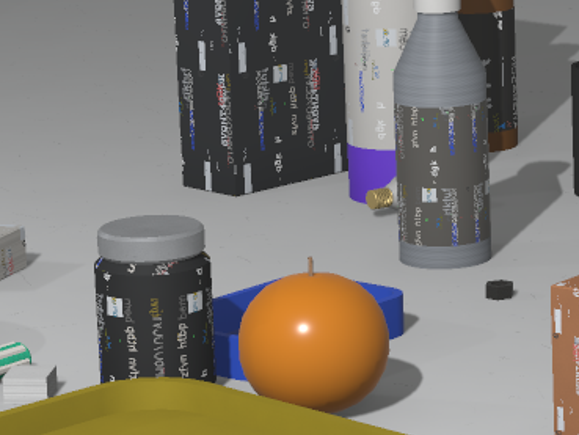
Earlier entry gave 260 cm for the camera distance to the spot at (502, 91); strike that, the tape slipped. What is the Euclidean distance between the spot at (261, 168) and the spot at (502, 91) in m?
I'd say 0.21 m.
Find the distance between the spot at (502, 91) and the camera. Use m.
I'd say 2.29 m.
